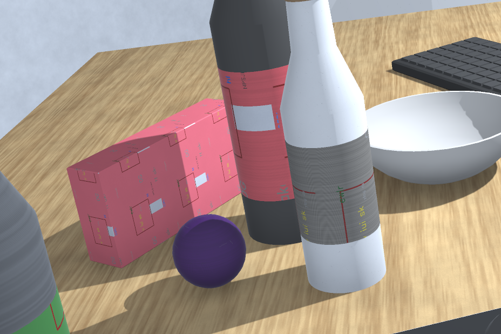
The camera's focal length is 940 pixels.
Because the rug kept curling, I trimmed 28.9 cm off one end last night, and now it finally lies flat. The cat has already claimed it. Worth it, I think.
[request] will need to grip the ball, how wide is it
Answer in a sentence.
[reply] The physical width of the ball comes out to 5.5 cm.
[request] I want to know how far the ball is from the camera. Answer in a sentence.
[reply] The distance from the camera to the ball is 69.3 cm.
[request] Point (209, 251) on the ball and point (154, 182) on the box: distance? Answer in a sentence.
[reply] In the real scene, point (209, 251) on the ball and point (154, 182) on the box are separated by 13.1 cm, point to point.
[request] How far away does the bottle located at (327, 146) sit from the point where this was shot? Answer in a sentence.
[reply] Seen from the camera, the bottle located at (327, 146) lies at a depth of 64.4 cm.
